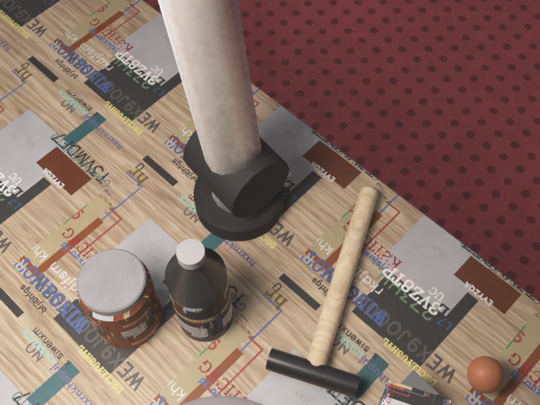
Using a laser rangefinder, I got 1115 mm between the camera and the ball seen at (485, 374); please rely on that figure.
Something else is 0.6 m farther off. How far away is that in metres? 1.715 m.
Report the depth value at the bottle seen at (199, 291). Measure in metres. About 1.05 m.
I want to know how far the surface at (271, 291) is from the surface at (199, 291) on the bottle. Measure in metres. About 0.217 m.
